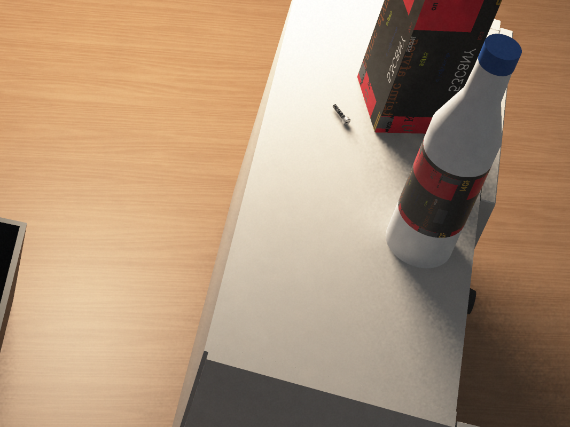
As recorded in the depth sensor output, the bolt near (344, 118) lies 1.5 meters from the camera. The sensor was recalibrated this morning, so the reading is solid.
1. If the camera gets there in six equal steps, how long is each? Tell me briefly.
That comes to 0.25 meters.
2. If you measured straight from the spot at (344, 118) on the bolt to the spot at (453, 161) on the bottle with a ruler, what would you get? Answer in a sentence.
The segment joining the spot at (344, 118) on the bolt and the spot at (453, 161) on the bottle has a length of 0.2 meters.
